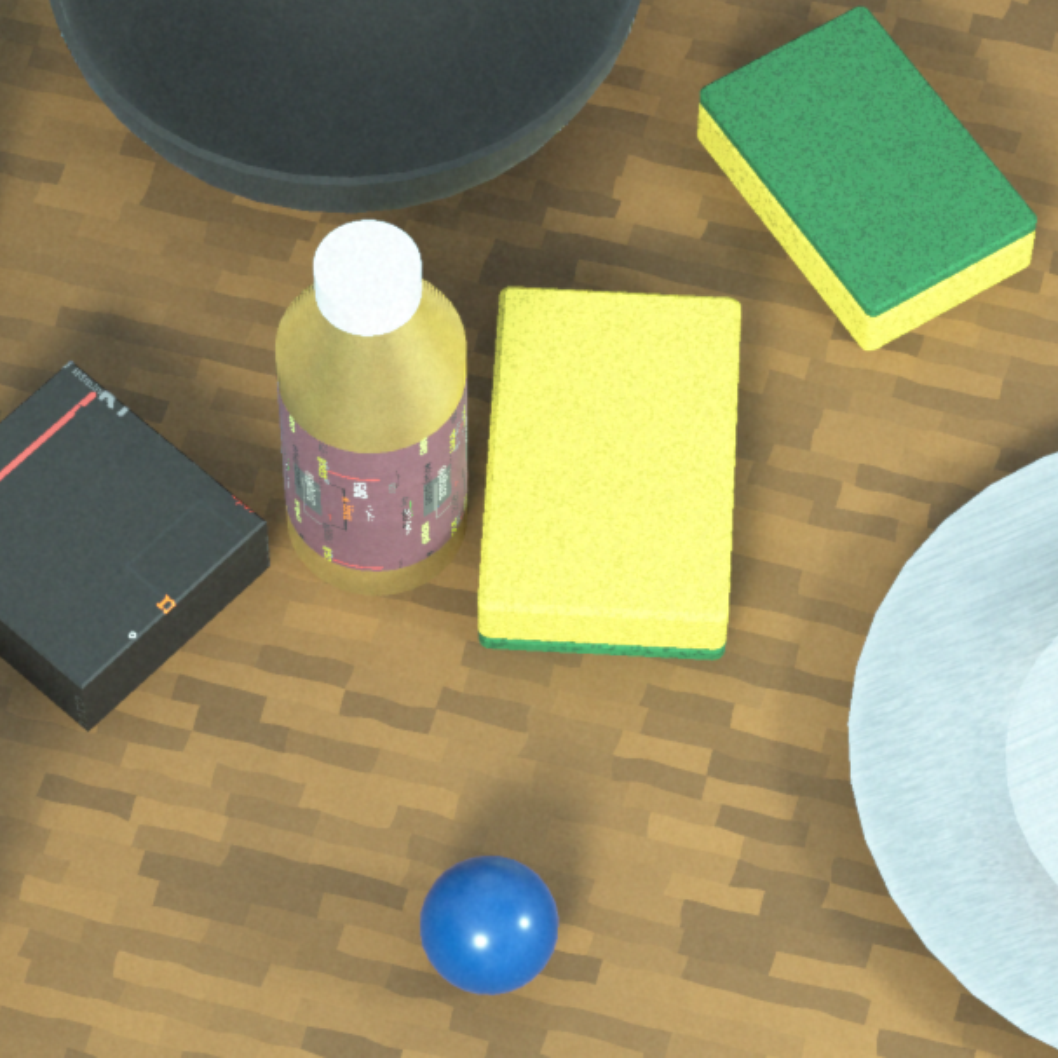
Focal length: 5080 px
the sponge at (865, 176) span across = 0.07 m
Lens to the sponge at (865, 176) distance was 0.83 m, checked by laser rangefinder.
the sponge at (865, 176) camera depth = 0.83 m
